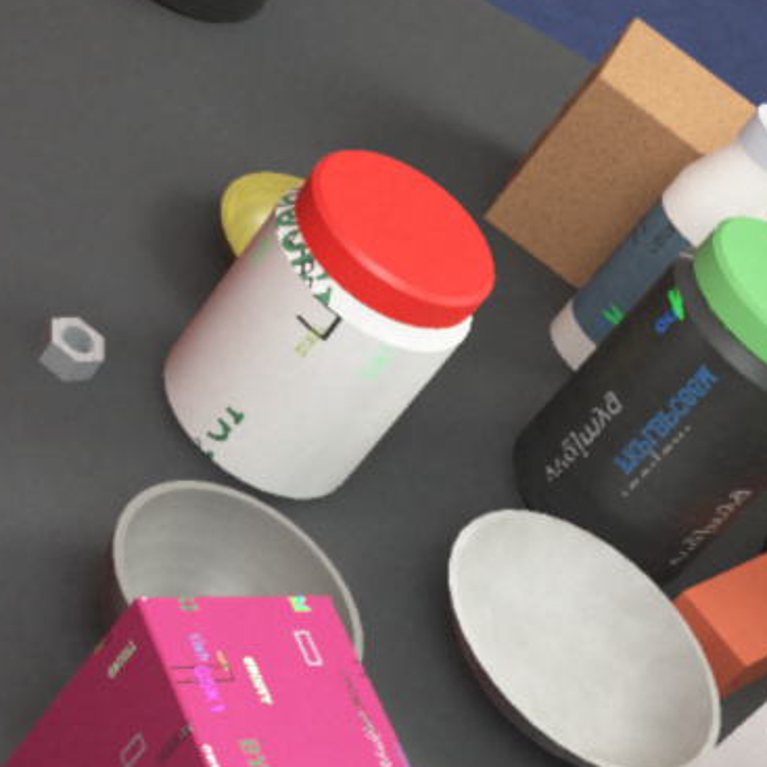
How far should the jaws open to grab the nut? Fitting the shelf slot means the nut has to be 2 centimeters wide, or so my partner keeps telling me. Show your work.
Distance from the camera ≈ 72.6 cm
Edges: (40, 349), (101, 349)
Size in the image = 101 - 40 = 61 px
Focal length ≈ 2180 px
Real size = distance from the camera * size in the image / focal length = 72.6 * 61 / 2180 = 2.0 cm
